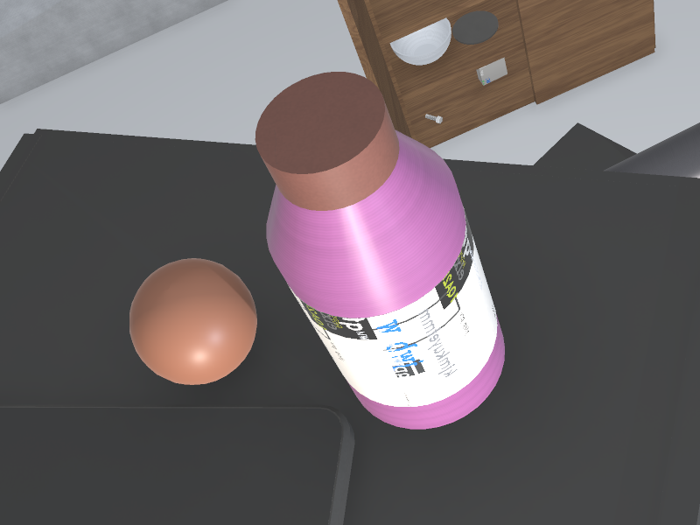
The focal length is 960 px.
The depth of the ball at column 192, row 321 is 28.2 cm.
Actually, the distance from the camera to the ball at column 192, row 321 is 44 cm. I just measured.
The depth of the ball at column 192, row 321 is 44 cm.
